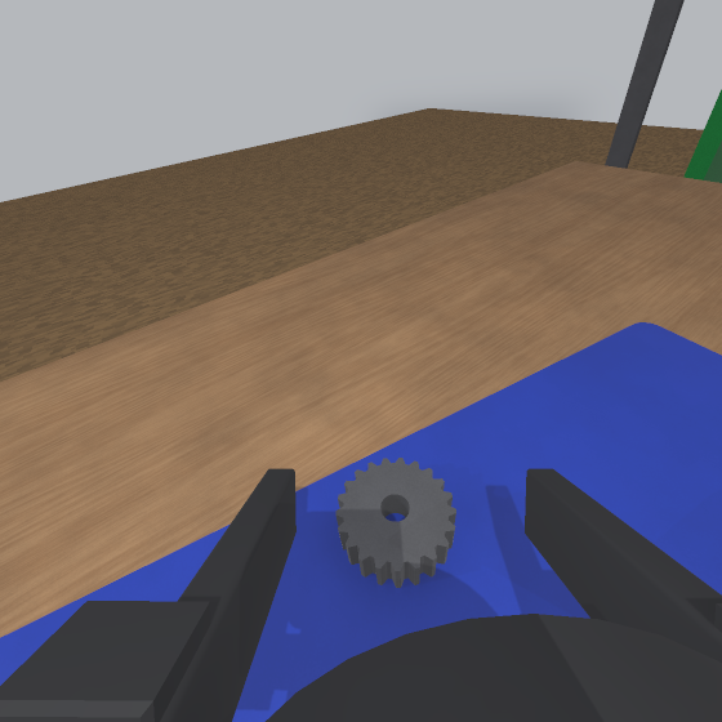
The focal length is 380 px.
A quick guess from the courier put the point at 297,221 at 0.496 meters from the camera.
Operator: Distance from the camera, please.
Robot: Approx. 2.35 meters.
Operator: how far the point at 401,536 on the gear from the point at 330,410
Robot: Approx. 0.094 meters.
